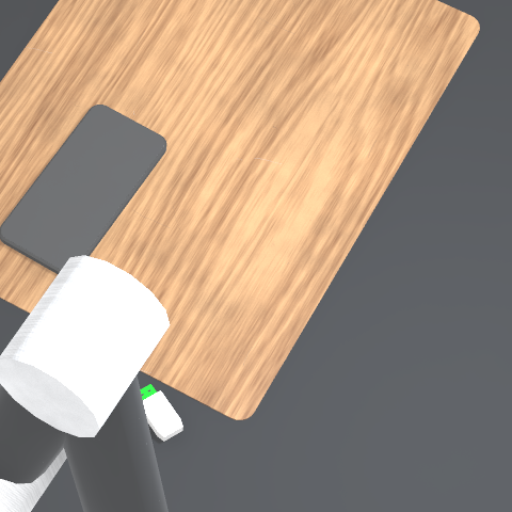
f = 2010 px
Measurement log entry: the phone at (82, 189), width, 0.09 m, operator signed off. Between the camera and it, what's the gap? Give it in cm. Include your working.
Physical size = 9.0 cm, as given
Edges: (48, 164), (118, 216)
Size in the image = √((118 − 48)² + (216 − 164)²) = 87 px
Depth = focal length × physical size / size in the image = 2010 × 9.0 / 87 = 207.9 cm
